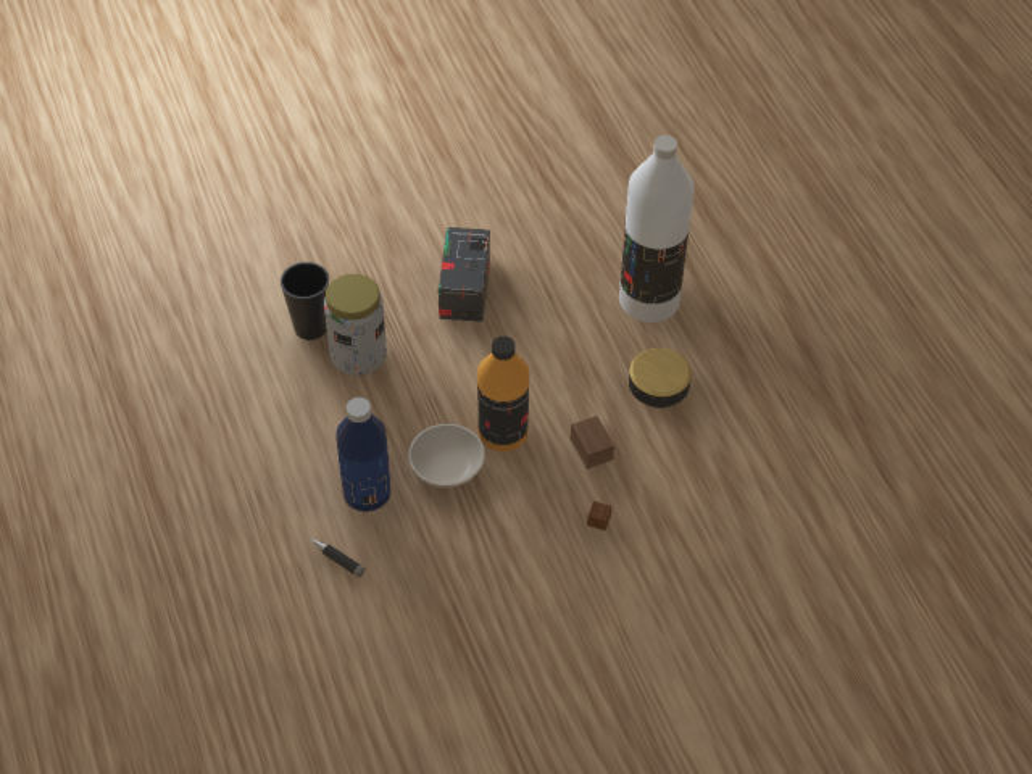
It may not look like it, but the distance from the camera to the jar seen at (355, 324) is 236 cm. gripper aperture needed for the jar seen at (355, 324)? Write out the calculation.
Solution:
Distance = 236.0 cm (your figure)
Edge pixels: (327, 326), (383, 322)
Size in the image = sqrt((383 - 327)^2 + (326 - 322)^2) = 56 px
Focal length: about 1750 px
Real size = distance * size in the image / focal length = 236.0 * 56 / 1750 = 7.6 cm
